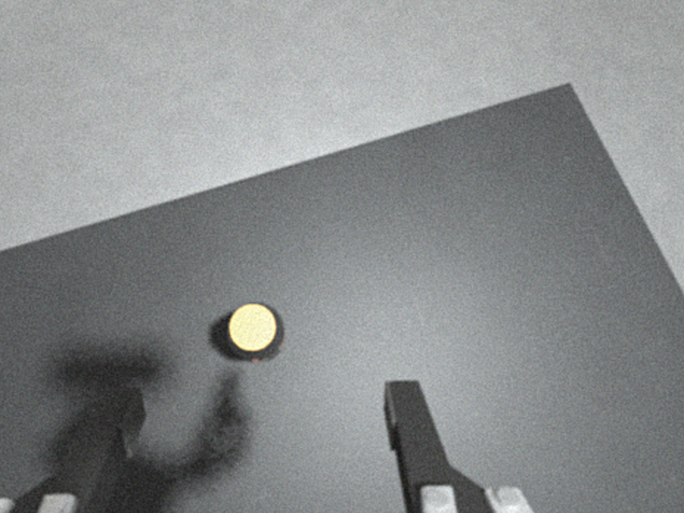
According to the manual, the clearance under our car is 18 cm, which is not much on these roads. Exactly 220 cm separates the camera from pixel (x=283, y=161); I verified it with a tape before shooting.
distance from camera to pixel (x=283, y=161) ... 220 cm
